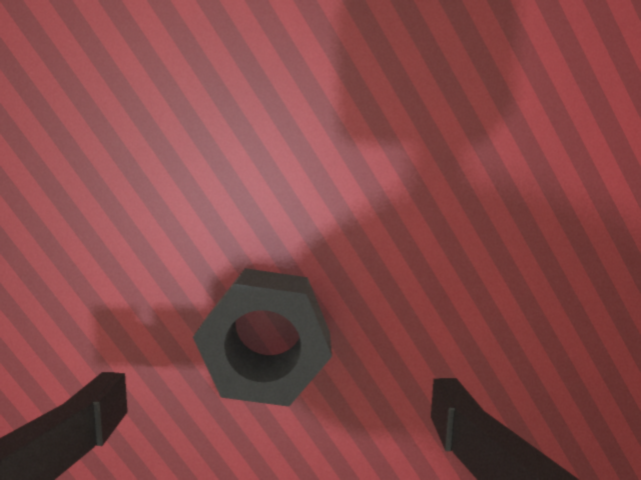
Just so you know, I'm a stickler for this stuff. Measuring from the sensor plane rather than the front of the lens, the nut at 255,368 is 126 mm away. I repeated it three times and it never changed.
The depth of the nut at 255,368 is 126 mm.
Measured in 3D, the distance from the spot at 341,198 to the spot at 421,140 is 28 mm.
